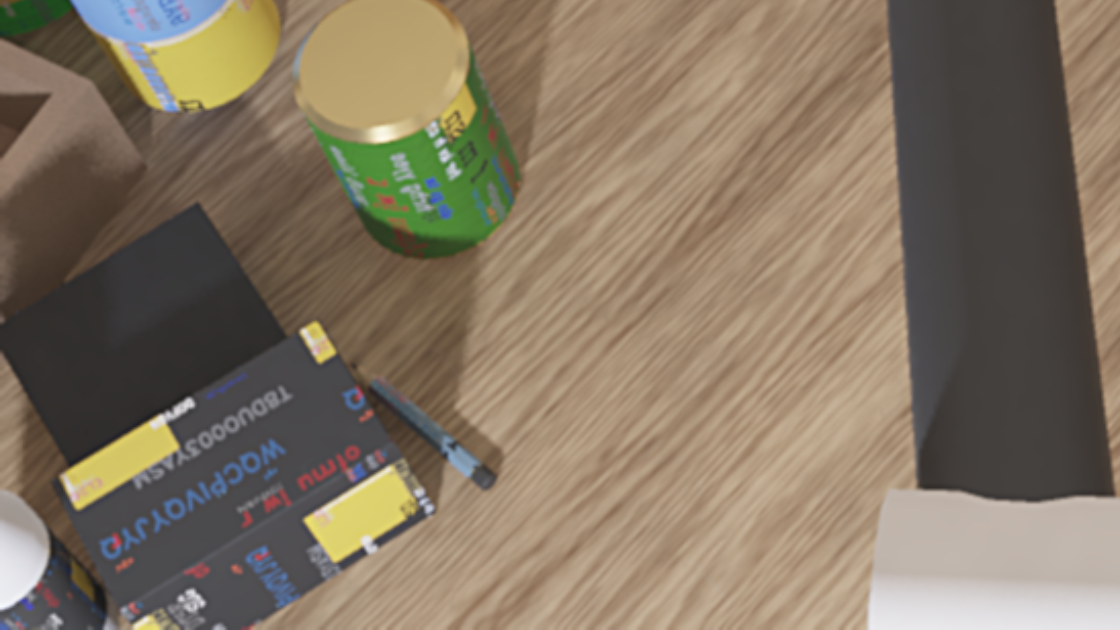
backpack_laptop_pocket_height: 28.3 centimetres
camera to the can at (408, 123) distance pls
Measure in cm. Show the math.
Actual size ≈ 7.2 cm
Endpoints: (330, 164), (486, 86)
Apparent size = √((486 - 330)² + (164 - 86)²) = 174 px
Focal length ≈ 2720 px
Depth = focal length · actual size / apparent size = 2720 · 7.2 / 174 = 112.6 cm
